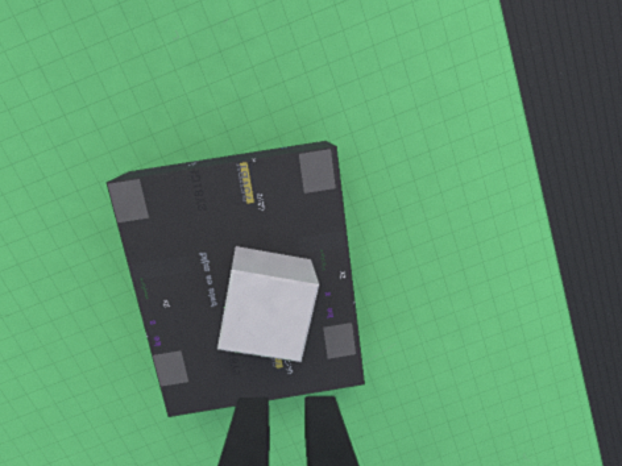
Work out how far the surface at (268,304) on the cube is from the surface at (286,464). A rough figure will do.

16 centimetres

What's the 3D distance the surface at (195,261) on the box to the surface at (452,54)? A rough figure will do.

16 centimetres

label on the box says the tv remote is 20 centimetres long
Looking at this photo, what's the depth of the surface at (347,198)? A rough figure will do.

26 centimetres

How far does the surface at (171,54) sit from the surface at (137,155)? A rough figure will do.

5 centimetres

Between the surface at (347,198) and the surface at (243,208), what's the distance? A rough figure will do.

7 centimetres

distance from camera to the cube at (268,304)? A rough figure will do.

19 centimetres

